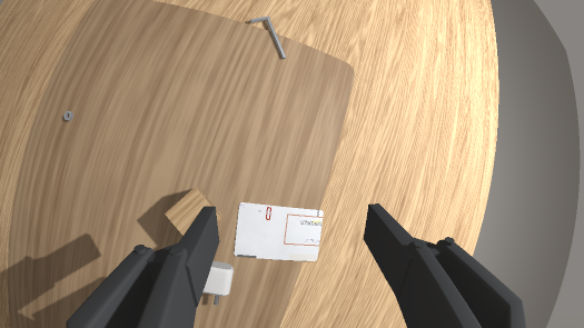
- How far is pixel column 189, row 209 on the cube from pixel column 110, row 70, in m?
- 0.179 m.
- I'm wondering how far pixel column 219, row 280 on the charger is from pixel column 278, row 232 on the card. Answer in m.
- 0.074 m.
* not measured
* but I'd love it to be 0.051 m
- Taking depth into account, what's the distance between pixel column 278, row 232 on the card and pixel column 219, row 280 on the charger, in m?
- 0.074 m.
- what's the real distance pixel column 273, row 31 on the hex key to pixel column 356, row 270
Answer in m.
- 0.283 m.
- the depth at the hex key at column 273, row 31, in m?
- 0.262 m.
